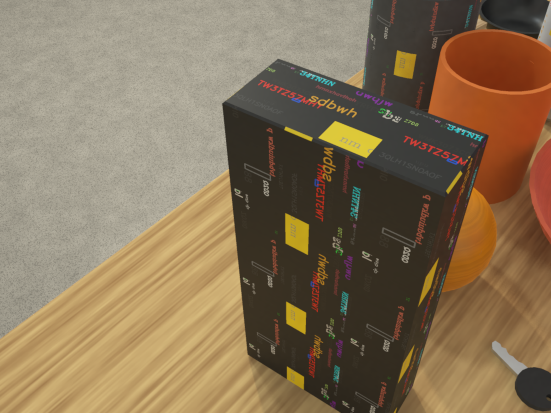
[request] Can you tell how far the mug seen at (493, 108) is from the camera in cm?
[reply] Approximately 36.4 cm.
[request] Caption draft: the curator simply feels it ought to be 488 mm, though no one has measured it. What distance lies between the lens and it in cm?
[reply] Approximately 36.4 cm.
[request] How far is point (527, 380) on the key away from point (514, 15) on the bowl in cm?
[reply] Approximately 40.5 cm.
